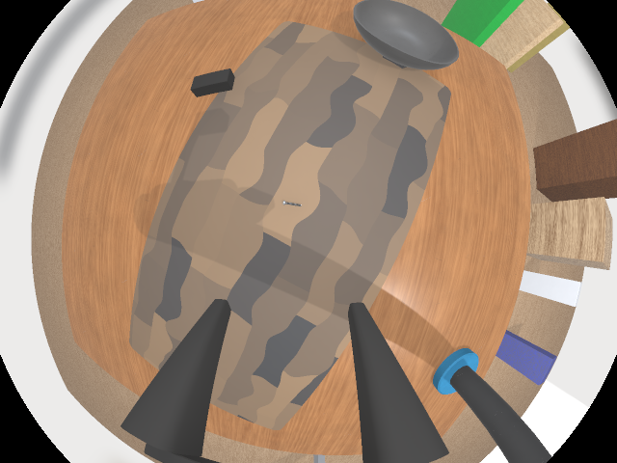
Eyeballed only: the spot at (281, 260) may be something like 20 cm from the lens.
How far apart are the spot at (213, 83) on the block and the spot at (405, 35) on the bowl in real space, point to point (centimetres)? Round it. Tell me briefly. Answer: My estimate is 34 cm.
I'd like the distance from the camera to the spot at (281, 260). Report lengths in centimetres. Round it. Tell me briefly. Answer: 24 cm, roughly.
